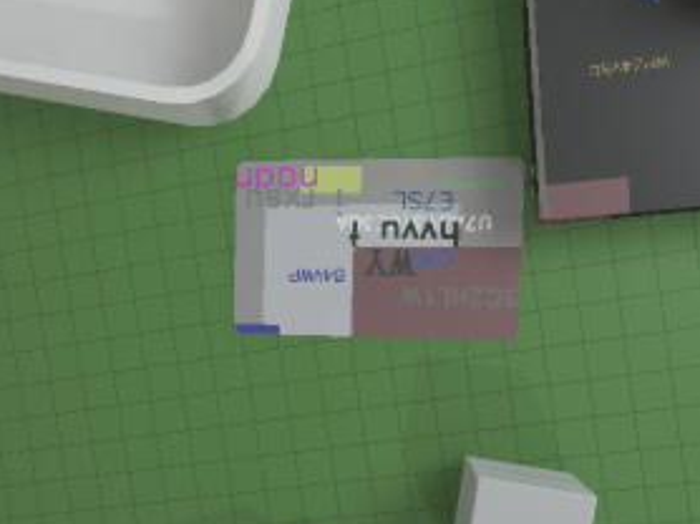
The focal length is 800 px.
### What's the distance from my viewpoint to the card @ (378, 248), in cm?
approximately 25.2 cm

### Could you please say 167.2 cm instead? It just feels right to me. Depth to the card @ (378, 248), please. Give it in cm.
approximately 25.2 cm

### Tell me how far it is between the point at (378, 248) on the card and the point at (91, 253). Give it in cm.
approximately 9.3 cm

